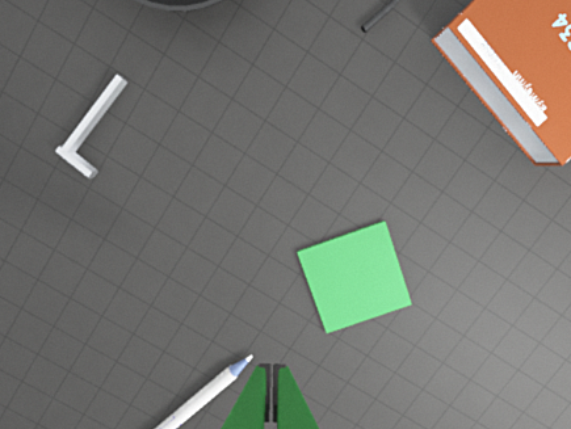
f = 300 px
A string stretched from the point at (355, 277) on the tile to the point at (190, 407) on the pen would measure 17.9 centimetres.
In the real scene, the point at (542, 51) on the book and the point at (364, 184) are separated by 14.9 centimetres, point to point.
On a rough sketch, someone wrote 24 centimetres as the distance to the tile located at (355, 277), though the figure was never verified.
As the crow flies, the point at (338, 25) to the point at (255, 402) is 24.8 centimetres.
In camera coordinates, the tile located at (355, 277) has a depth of 25.6 centimetres.
